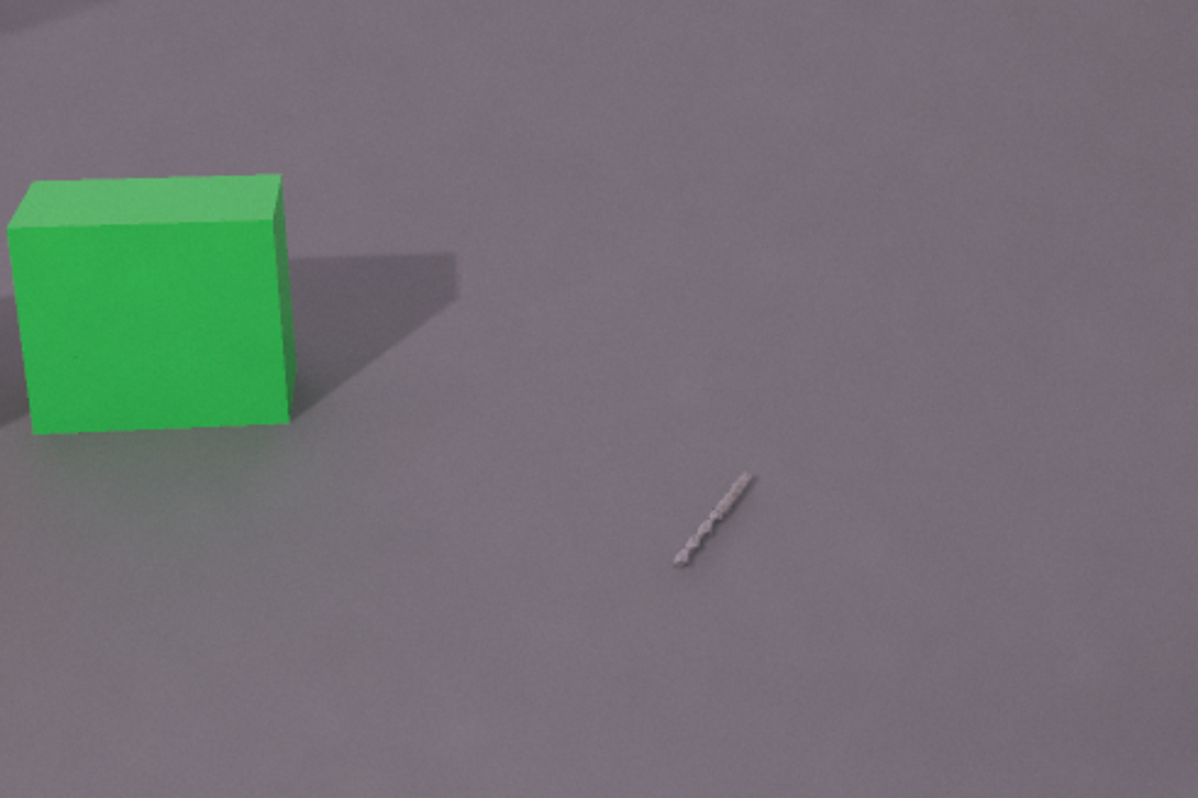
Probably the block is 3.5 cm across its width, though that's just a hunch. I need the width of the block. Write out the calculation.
Depth ~ 61.0 cm
Edge pixels: (18, 308), (289, 297)
Size in the image = sqrt((289 - 18)**2 + (308 - 297)**2) = 271 px
Focal length ~ 2250 px
Physical size = depth * size in the image / focal length = 61.0 * 271 / 2250 = 7.3 cm
